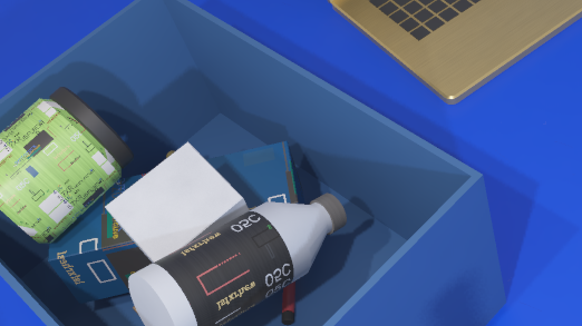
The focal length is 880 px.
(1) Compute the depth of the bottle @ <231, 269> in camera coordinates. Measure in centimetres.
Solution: ~60.9cm
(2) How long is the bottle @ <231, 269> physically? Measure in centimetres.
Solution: ~16.8cm
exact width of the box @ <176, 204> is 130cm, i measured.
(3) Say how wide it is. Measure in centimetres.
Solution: 130cm can't be right. It looks like about 7.9cm.
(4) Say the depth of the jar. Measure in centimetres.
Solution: ~66.7cm
